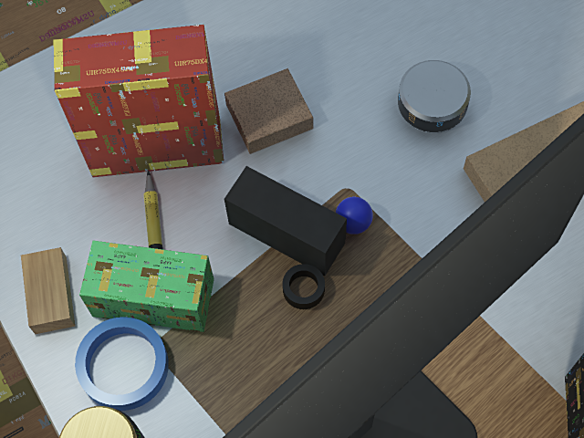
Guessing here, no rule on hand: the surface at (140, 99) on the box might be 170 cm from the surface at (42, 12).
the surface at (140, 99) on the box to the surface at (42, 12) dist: 136.3 cm
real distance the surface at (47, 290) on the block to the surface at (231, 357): 21.6 cm
